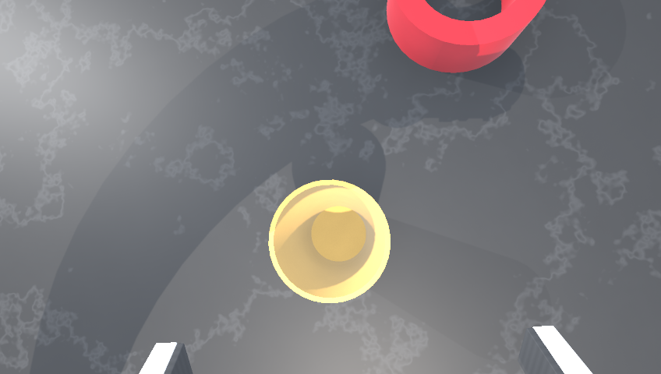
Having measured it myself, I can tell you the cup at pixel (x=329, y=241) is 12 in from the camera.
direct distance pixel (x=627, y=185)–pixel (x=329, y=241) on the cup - 10 in
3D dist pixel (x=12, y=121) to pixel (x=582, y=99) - 20 in
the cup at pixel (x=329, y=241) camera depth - 12 in
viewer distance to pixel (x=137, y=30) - 13 in
